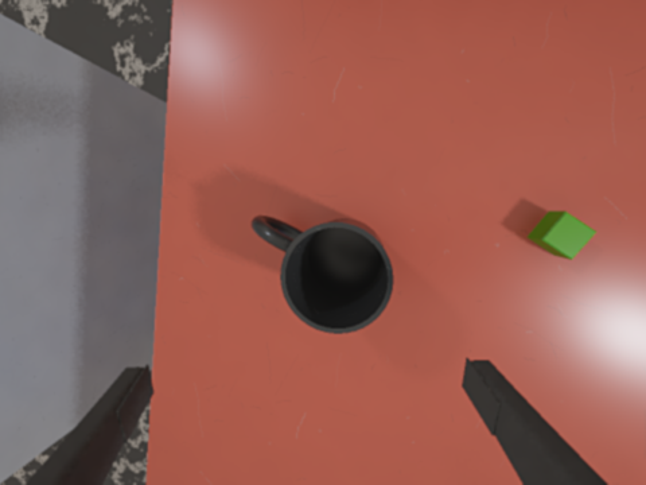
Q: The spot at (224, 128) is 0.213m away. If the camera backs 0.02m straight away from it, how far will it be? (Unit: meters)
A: That comes to 0.233m.
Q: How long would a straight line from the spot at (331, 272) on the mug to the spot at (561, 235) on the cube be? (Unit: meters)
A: Straight line: 0.121m.
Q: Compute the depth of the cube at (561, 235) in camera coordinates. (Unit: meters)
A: 0.18m from the camera.
